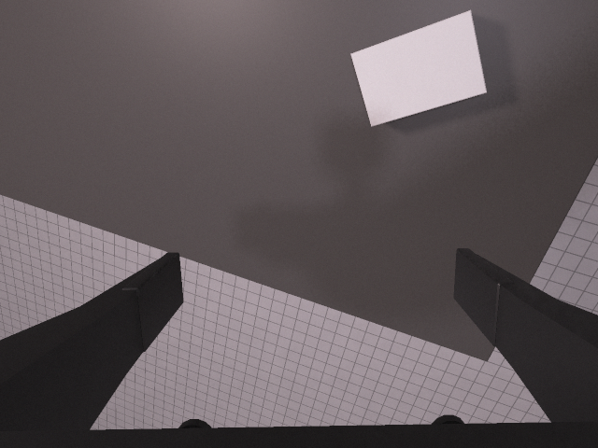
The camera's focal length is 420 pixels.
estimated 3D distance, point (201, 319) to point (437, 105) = 136.4 cm.
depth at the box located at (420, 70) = 36.5 cm.
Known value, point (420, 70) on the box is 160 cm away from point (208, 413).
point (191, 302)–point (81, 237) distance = 42.9 cm.
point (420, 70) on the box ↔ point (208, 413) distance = 160 cm.
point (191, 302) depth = 141.6 cm.
